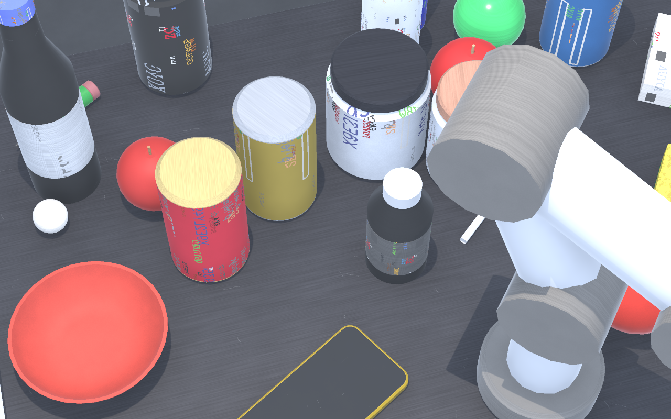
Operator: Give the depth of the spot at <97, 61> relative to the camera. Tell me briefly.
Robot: The spot at <97, 61> sits 114.5 cm from the camera.
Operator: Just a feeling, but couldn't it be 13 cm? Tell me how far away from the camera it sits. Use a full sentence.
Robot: Seen from the camera, the spot at <97, 61> lies at a depth of 114.5 cm.
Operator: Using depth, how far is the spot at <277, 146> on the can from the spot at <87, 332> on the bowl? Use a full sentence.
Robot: Measured point to point, the spot at <277, 146> on the can and the spot at <87, 332> on the bowl are 21.6 cm apart.
